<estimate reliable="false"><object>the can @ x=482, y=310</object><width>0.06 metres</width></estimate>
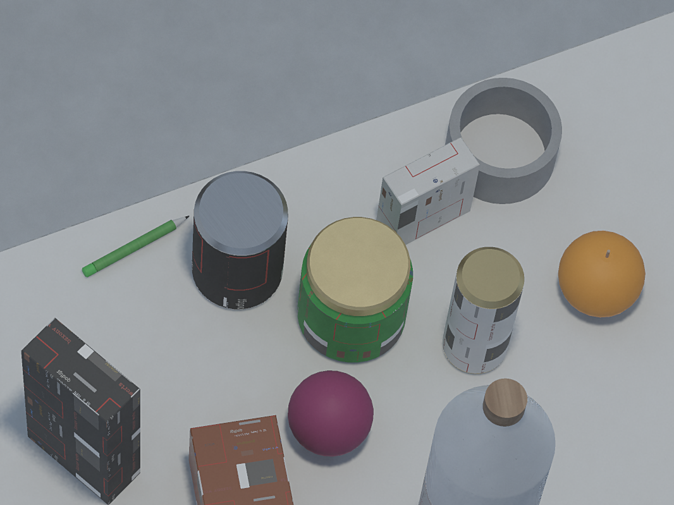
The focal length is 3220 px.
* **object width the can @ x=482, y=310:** 0.05 metres
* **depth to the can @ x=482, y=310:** 2.49 metres
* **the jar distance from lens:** 2.51 metres
